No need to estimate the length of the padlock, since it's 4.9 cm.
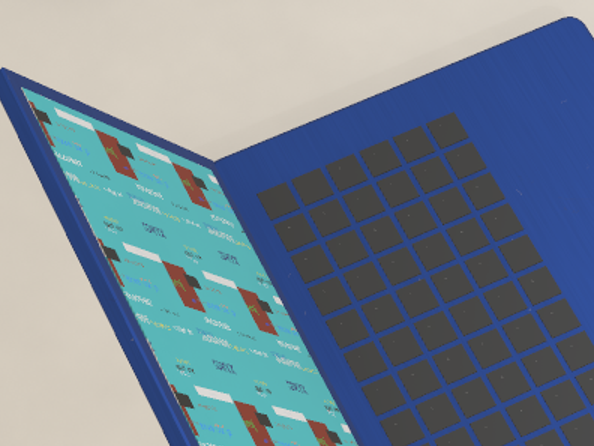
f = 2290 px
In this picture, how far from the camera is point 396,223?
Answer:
113.7 cm
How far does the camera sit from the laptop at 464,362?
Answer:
110.4 cm
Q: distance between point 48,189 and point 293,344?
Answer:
17.8 cm
